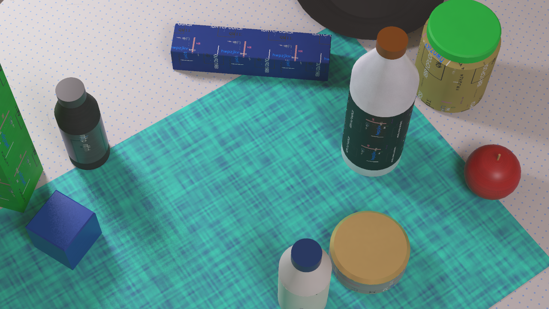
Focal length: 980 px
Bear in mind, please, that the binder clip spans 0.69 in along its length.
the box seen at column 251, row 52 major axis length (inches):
7.3
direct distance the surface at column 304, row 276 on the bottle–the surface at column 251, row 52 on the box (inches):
12.4
